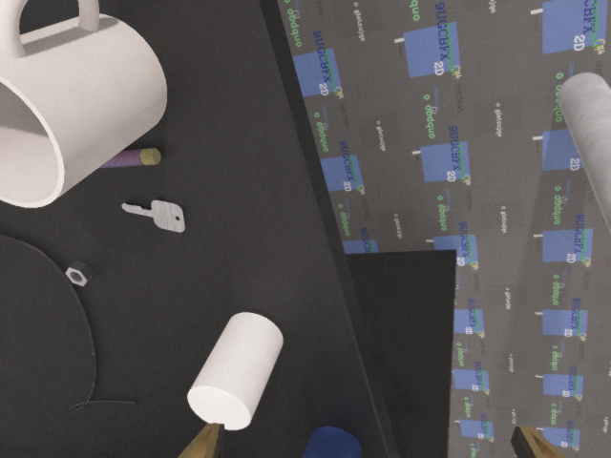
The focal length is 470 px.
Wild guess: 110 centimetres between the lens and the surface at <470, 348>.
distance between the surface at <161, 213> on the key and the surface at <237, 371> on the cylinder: 13.2 centimetres
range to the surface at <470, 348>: 146.6 centimetres
